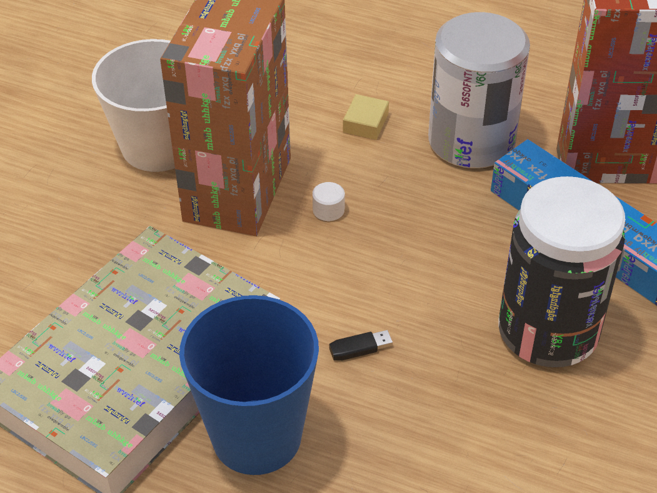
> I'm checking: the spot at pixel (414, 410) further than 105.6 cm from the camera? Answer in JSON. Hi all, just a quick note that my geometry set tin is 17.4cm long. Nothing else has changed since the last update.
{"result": false}
